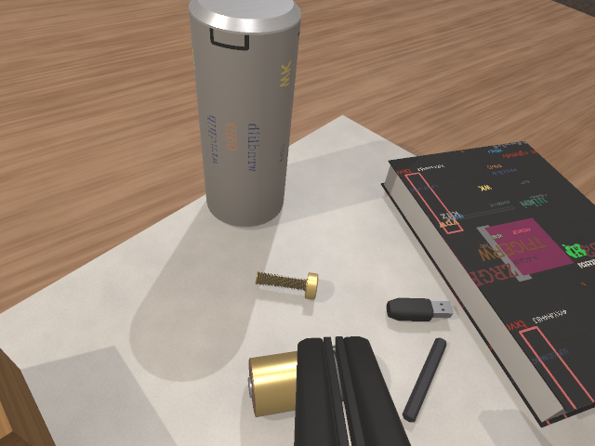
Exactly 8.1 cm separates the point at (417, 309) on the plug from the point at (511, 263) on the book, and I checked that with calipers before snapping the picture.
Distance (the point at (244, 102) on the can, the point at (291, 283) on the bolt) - 12.7 cm.
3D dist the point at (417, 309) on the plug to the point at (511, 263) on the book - 8.1 cm.
